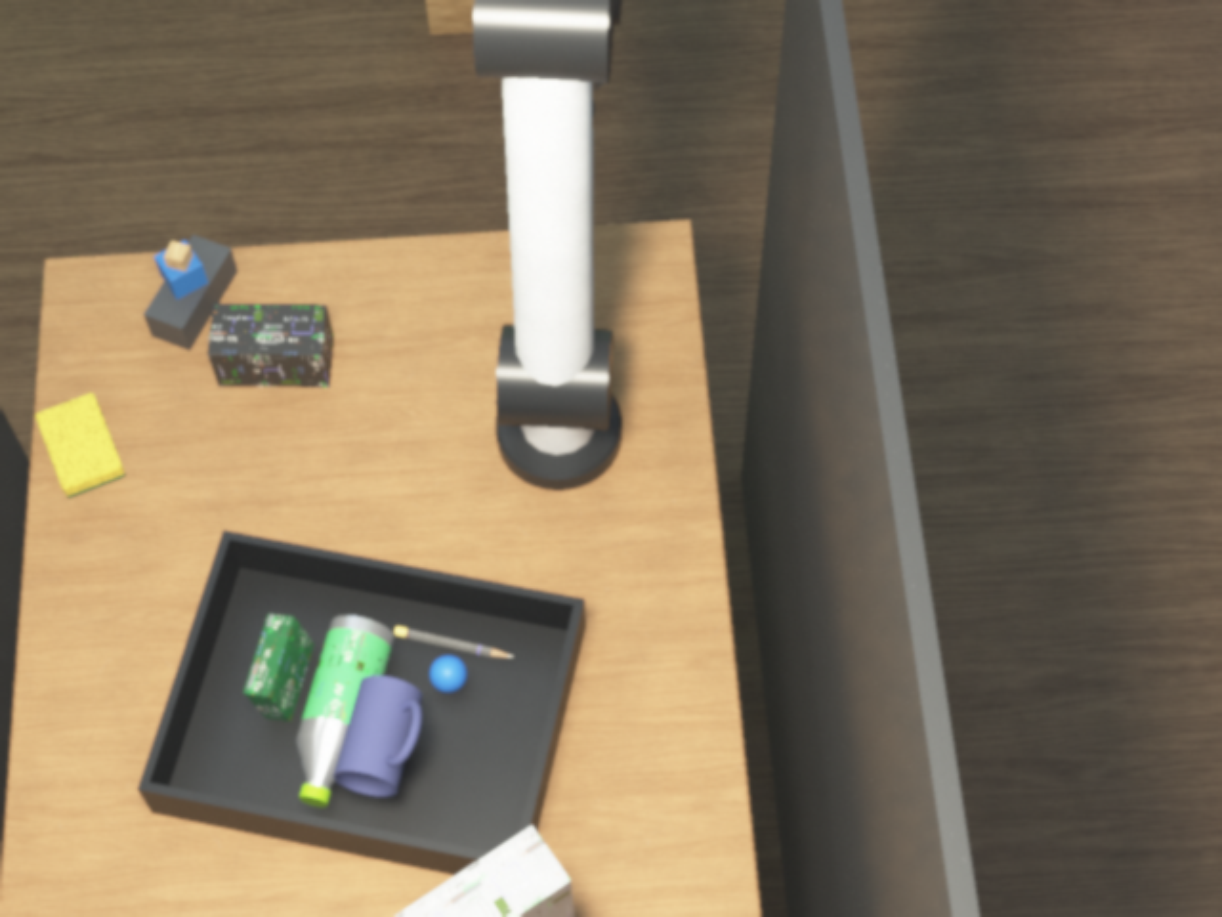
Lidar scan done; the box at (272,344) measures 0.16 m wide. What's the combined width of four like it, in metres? 0.64 m
